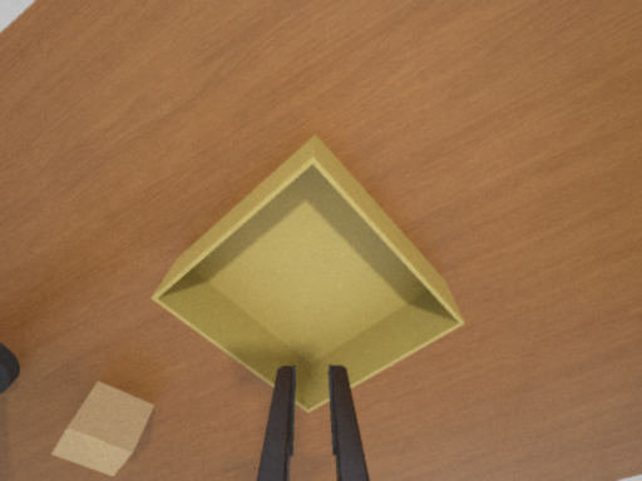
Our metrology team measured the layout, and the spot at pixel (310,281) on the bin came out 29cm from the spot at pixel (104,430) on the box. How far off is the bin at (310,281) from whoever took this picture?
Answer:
37.3cm.
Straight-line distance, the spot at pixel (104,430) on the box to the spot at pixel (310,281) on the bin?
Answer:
29cm.
